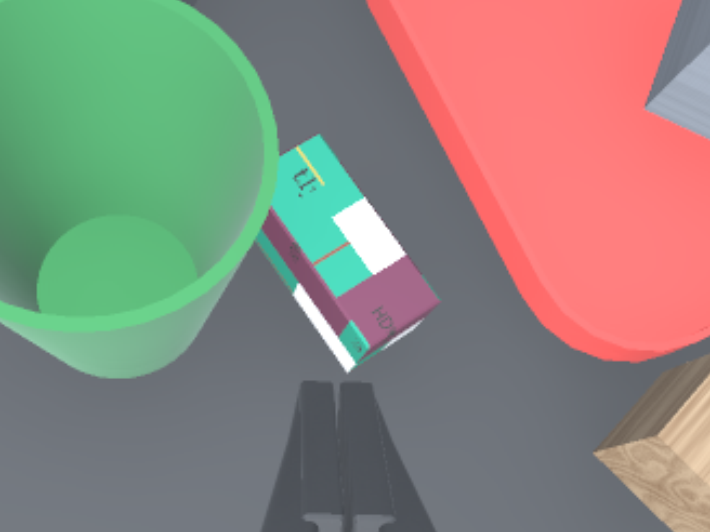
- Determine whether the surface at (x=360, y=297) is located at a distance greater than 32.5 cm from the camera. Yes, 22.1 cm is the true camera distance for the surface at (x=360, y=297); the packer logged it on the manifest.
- no
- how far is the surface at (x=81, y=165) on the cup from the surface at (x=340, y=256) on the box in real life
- 7.1 cm
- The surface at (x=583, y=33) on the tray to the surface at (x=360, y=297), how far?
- 13.6 cm
